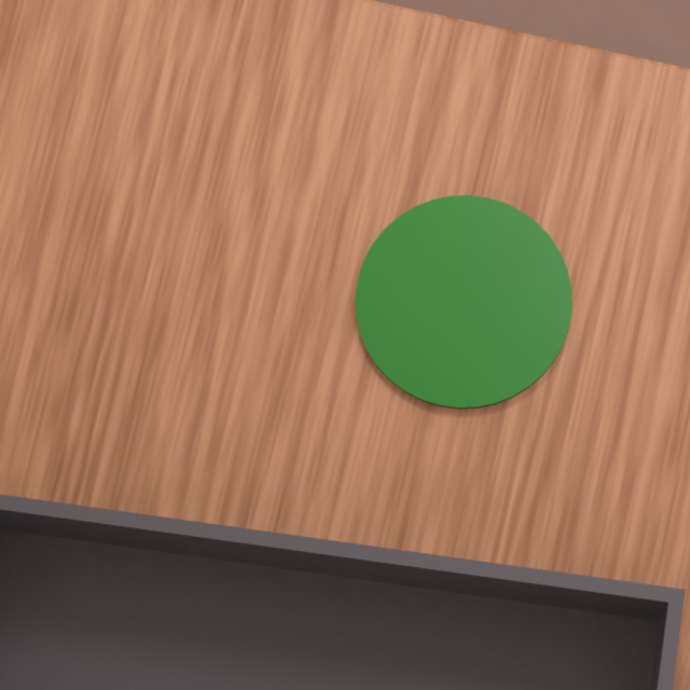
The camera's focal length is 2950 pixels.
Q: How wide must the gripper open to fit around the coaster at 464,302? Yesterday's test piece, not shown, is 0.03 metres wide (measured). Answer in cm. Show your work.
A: Distance: about 125.1 cm
Edge pixels: (356, 302), (571, 302)
Span in the image = 571 - 356 = 215 px
True span = distance * span in the image / focal length = 125.1 * 215 / 2950 = 9.1 cm
